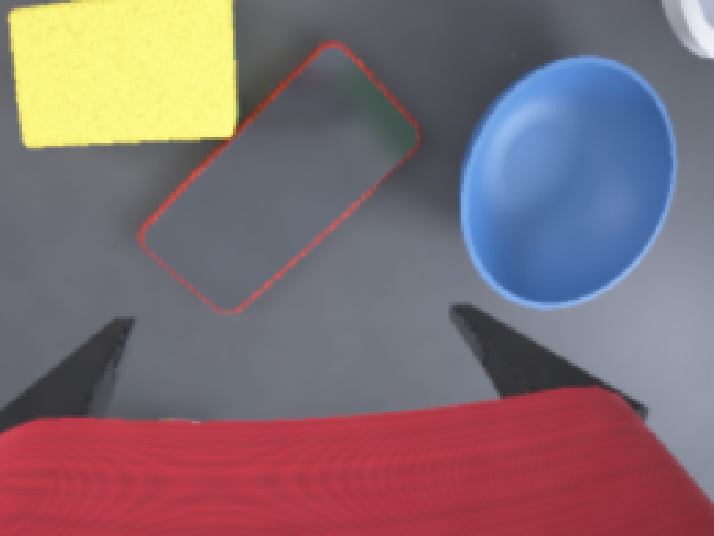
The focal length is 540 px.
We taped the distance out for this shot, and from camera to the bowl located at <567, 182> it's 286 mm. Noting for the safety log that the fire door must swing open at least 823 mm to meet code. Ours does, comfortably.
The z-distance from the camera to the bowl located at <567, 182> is 286 mm.
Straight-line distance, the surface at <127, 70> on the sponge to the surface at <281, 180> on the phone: 91 mm.
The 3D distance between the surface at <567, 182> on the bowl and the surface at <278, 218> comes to 160 mm.
